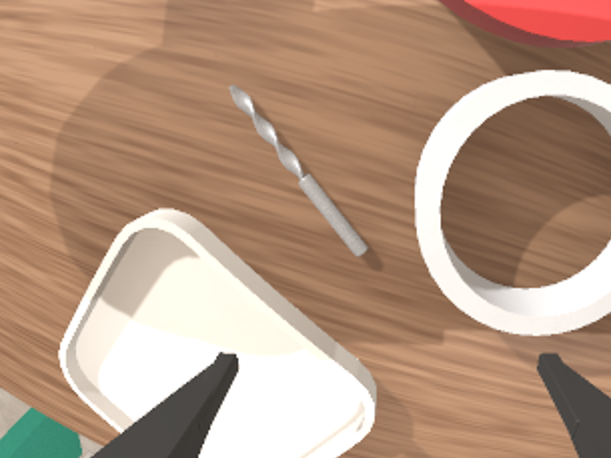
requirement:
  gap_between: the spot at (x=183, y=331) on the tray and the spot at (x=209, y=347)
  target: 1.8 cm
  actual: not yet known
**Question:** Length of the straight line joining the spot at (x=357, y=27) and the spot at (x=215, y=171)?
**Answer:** 7.6 cm

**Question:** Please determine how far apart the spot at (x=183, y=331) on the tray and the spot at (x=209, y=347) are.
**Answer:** 1.4 cm

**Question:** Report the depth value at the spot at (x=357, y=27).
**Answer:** 14.6 cm

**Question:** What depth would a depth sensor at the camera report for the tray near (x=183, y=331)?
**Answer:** 19.6 cm

